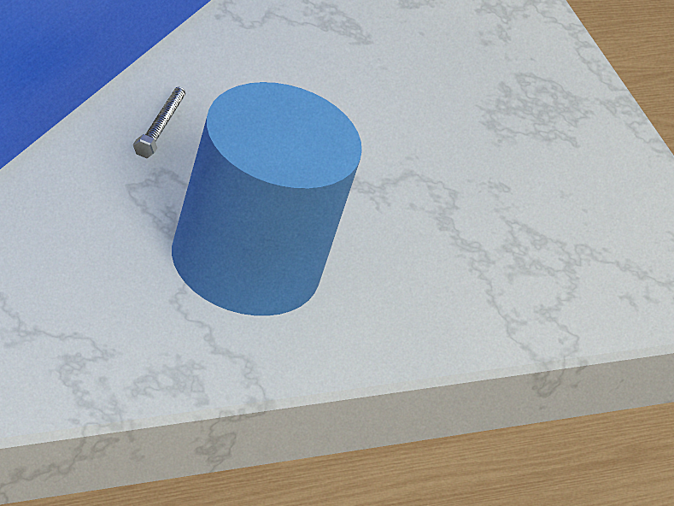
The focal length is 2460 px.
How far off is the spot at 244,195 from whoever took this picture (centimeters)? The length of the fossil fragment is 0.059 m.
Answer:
roughly 68.8 centimetres
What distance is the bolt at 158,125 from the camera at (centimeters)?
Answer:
roughly 76.2 centimetres
